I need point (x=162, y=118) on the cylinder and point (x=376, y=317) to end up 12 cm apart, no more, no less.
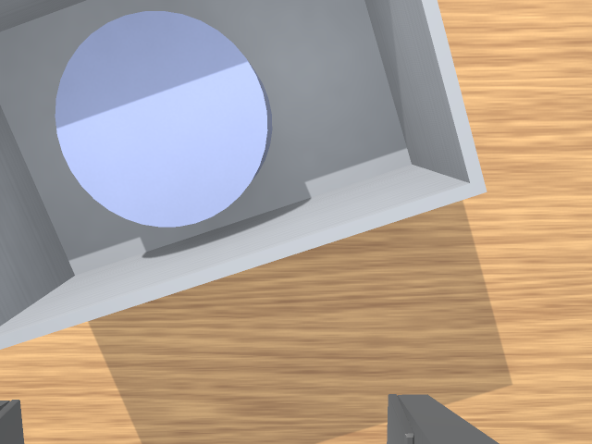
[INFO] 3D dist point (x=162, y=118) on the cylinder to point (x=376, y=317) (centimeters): 10
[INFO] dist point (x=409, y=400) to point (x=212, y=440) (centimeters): 11
